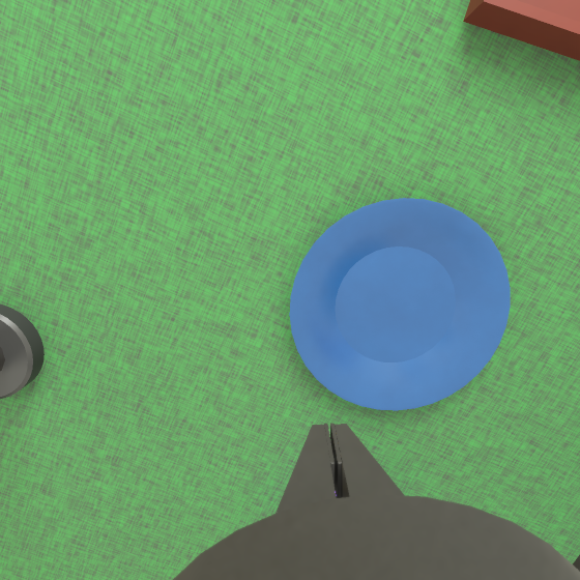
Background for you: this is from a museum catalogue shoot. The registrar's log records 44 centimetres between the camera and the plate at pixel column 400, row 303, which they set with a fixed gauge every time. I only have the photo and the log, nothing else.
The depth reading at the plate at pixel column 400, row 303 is 44 centimetres.
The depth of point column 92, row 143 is 40 centimetres.
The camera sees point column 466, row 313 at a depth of 44 centimetres.
